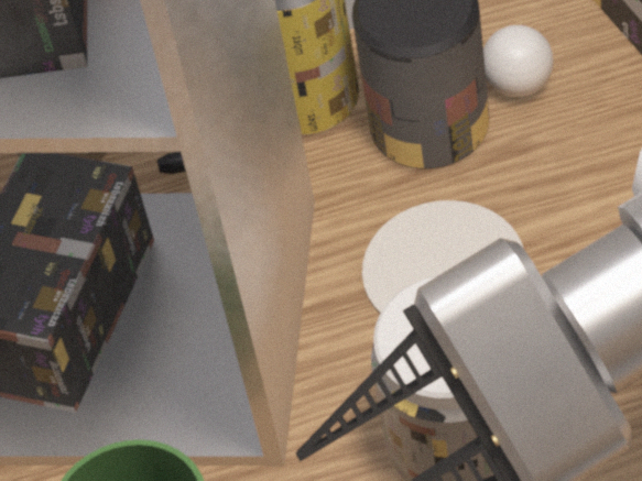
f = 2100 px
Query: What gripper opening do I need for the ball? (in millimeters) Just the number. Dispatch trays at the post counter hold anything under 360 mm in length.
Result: 41
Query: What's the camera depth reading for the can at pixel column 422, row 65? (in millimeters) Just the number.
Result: 1197
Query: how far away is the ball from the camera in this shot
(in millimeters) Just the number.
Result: 1276
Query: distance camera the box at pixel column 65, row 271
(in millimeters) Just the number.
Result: 1135
